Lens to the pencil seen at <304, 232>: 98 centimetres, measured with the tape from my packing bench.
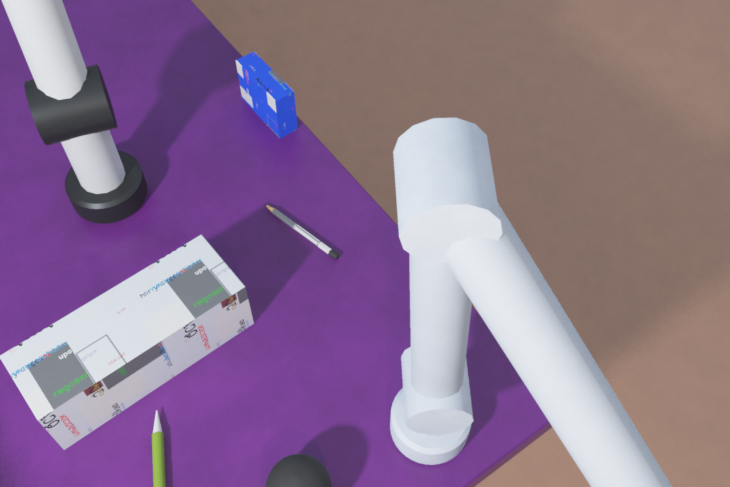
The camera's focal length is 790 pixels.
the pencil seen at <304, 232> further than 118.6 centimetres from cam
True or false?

False.

